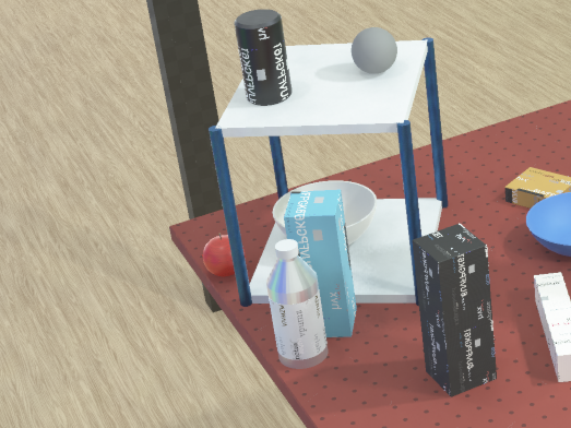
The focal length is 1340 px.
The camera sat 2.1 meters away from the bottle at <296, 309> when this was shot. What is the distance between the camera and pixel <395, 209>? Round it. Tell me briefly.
2.5 meters.

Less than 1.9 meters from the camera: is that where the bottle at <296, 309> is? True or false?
false

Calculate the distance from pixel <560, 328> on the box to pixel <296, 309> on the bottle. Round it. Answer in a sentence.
It comes to 0.4 meters.

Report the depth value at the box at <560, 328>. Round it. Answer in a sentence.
That's 2.1 meters.

